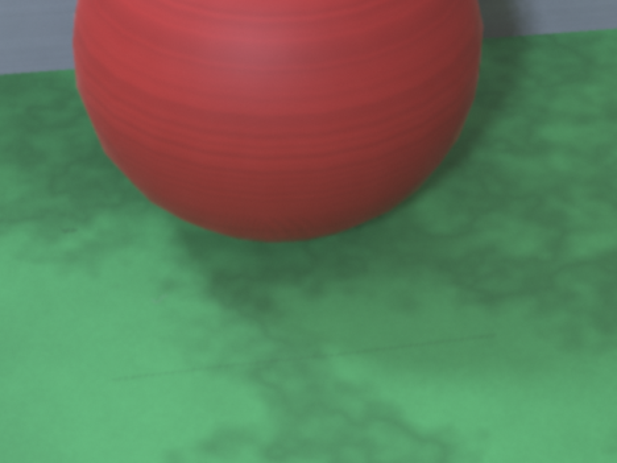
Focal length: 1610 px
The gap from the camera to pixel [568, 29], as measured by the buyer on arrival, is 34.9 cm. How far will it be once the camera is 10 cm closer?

24.9 cm

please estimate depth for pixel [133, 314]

~27.7 cm

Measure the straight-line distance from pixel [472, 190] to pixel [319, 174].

~5.5 cm

